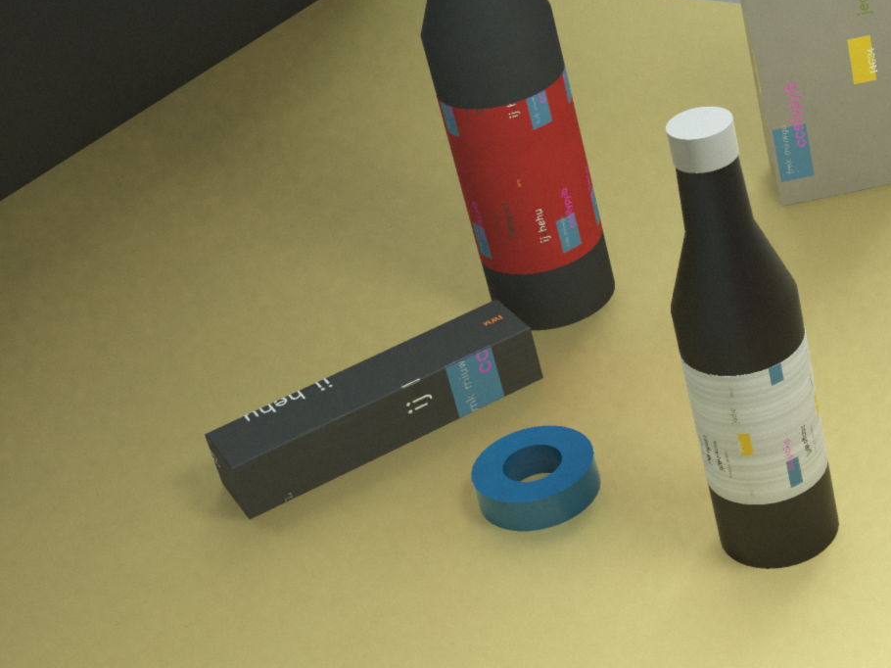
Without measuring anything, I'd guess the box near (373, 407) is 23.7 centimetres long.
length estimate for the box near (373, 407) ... 19 centimetres
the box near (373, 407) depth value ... 113.6 centimetres
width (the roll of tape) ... 6.5 centimetres
